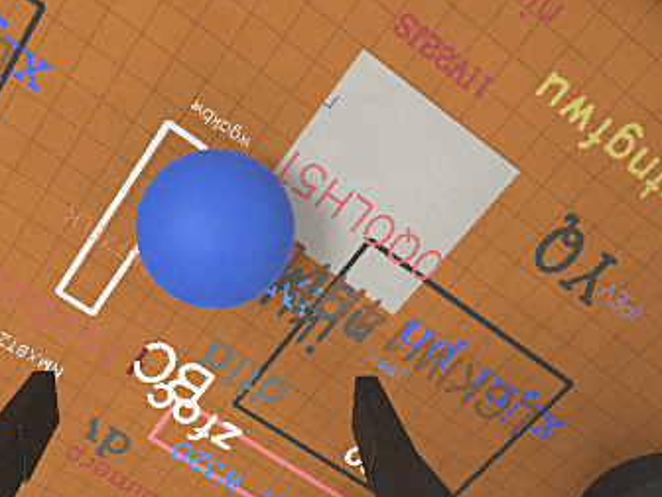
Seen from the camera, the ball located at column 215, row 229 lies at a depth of 8 inches.
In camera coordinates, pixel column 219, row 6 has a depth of 9.4 inches.
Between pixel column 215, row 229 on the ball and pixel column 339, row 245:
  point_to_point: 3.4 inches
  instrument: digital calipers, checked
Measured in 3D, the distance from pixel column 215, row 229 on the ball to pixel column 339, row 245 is 3.4 inches.
